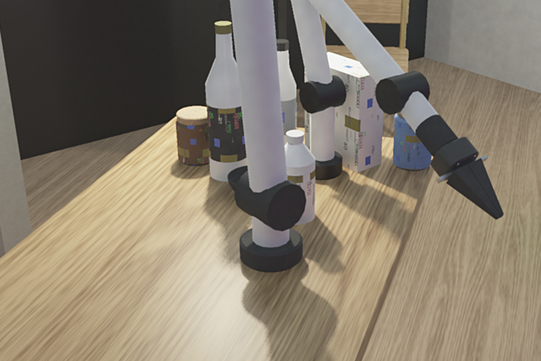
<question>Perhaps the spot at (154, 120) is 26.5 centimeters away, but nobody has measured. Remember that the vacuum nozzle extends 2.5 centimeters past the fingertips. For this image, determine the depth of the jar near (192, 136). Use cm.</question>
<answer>160.2 centimeters</answer>
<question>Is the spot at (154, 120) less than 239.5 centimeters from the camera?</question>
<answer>nope</answer>
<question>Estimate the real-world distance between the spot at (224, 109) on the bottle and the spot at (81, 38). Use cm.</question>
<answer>251.5 centimeters</answer>
